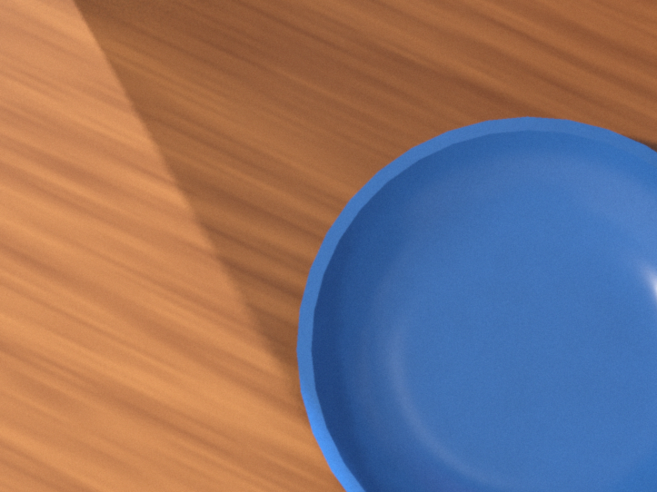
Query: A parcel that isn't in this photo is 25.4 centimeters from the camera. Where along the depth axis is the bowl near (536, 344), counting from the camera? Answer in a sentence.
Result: It's 42.9 centimeters away.
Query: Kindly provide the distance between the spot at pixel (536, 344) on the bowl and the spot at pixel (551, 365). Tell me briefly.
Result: Looks like 0.5 centimeters.
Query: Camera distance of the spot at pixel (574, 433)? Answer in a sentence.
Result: The depth is 42.4 centimeters.
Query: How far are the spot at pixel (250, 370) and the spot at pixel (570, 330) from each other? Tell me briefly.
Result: 7 centimeters or so.
